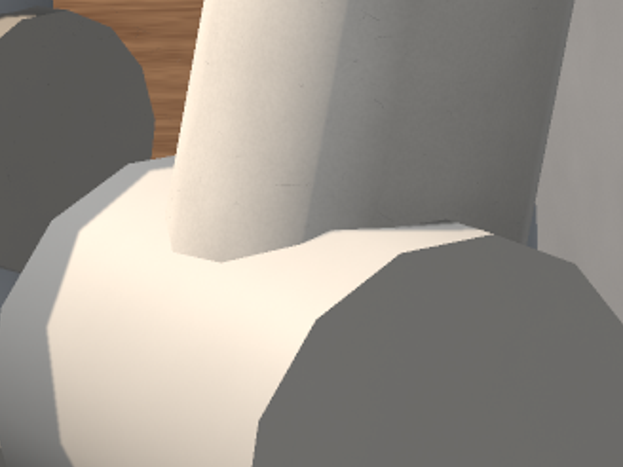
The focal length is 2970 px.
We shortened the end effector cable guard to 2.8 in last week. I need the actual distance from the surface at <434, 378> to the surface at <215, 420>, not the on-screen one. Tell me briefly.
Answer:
About 1.8 in, straight-line.
